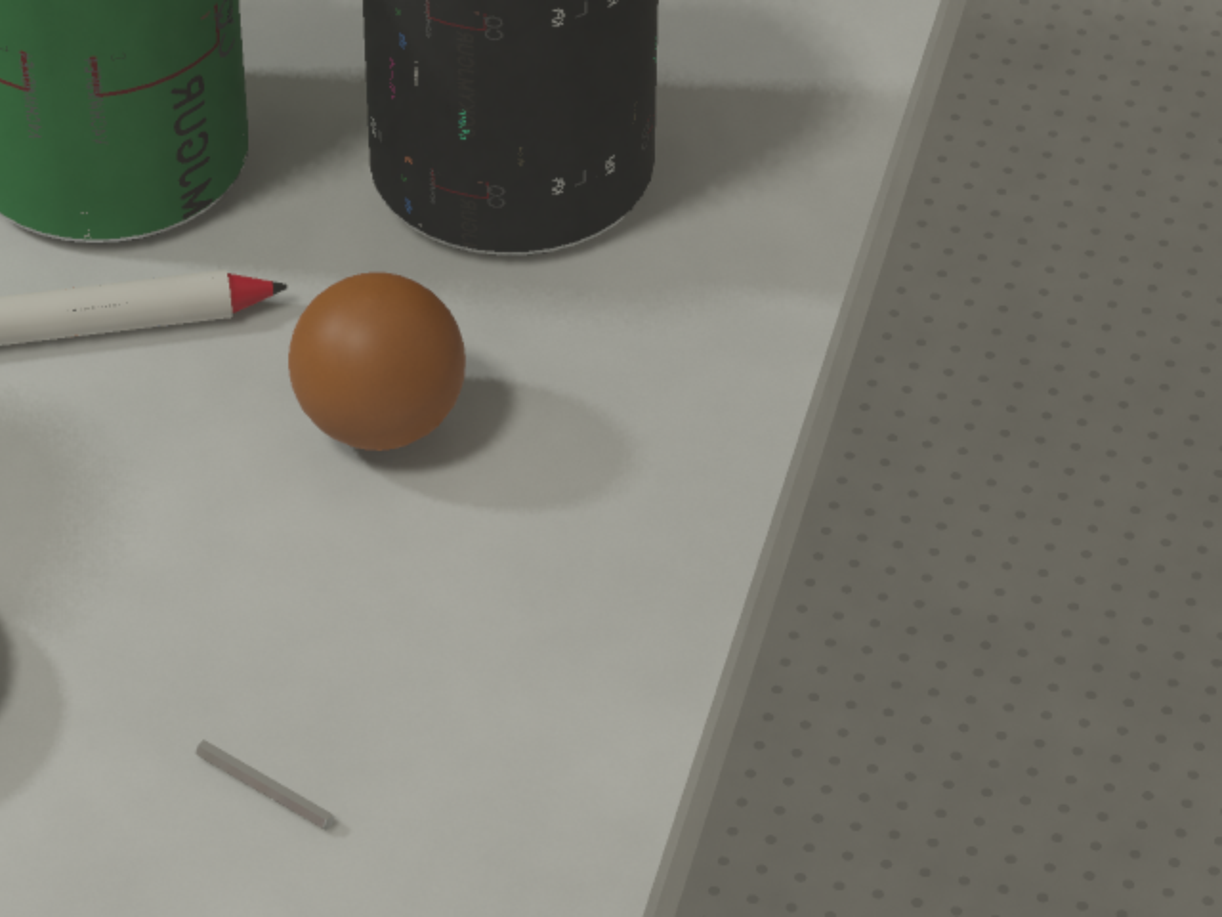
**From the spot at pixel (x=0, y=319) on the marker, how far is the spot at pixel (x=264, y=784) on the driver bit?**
Approximately 161 millimeters.

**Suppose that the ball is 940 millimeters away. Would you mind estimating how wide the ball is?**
Approximately 42 millimeters.

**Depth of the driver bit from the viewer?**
Approximately 892 millimeters.

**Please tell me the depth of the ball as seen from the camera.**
940 millimeters.

